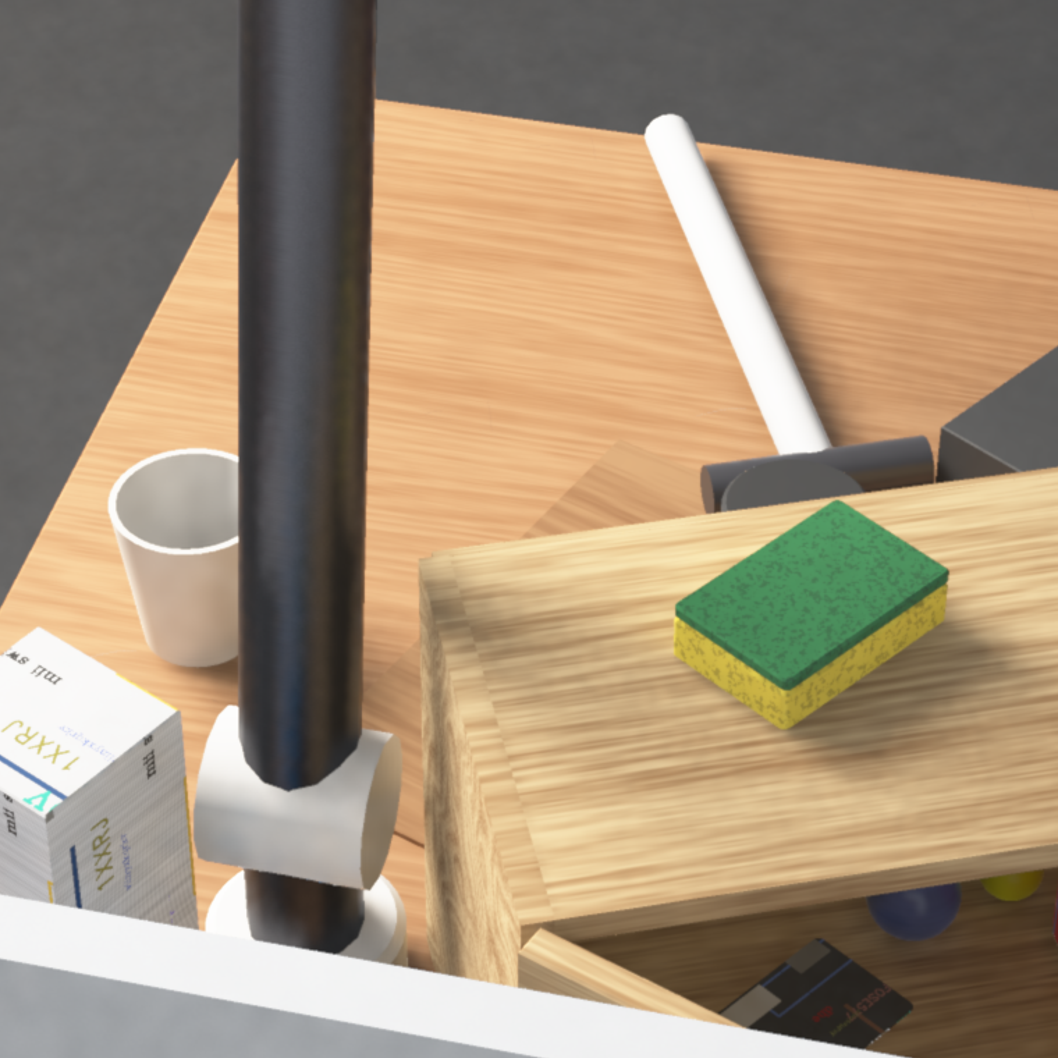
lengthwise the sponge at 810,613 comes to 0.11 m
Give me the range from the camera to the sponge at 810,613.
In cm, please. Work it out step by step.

True span = 11.0 cm, as given
Edge pixels: (712, 680), (908, 543)
Apparent span = √((908 − 712)² + (680 − 543)²) = 239 px
Focal length ≈ 3490 px
Distance = focal length × true span ÷ apparent span = 3490 × 11.0 ÷ 239 = 160.6 cm
